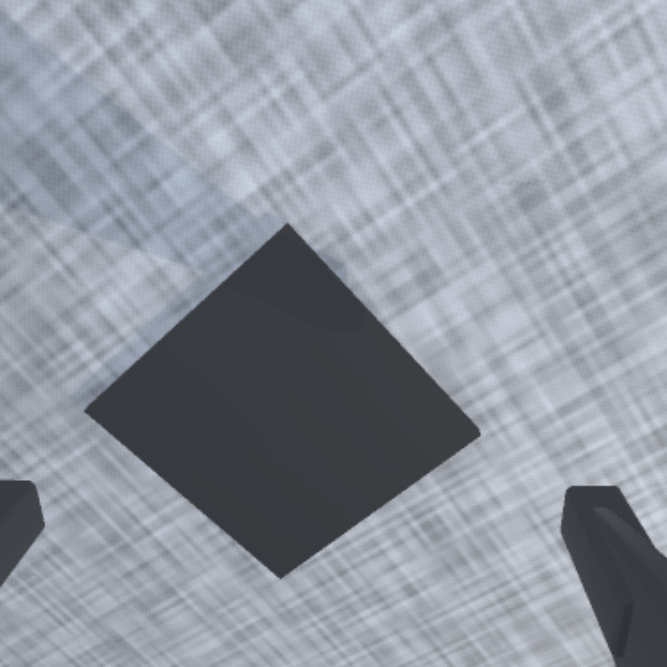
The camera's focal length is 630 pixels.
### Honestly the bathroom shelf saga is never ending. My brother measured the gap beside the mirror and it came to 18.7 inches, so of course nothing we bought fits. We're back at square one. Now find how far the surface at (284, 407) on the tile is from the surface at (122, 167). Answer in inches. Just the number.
2.6

